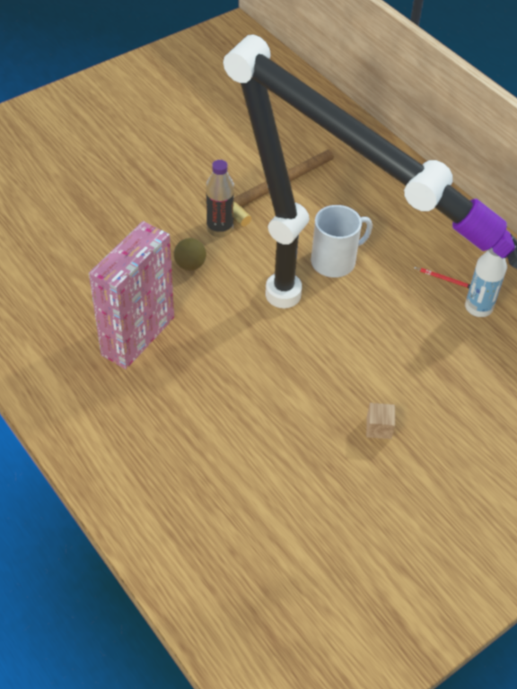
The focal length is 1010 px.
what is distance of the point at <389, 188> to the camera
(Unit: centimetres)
218 cm
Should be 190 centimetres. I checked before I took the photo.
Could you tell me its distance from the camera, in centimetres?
190 cm
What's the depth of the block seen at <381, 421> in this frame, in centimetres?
153 cm
